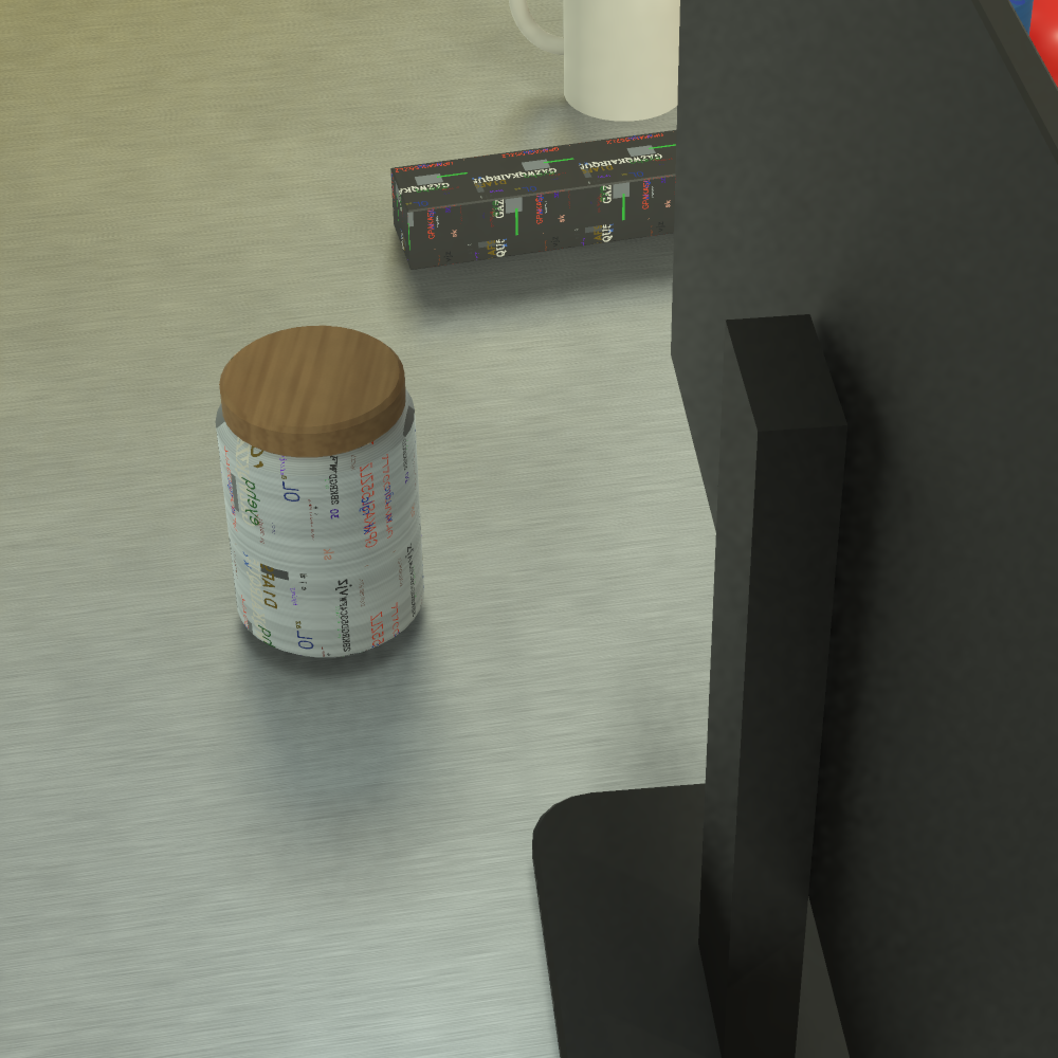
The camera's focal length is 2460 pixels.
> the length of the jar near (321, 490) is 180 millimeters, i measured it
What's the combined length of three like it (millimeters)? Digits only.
540
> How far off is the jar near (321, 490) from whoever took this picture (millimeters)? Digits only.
1267
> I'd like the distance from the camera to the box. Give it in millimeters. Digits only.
1641
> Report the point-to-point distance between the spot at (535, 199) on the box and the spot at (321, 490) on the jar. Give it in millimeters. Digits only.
439
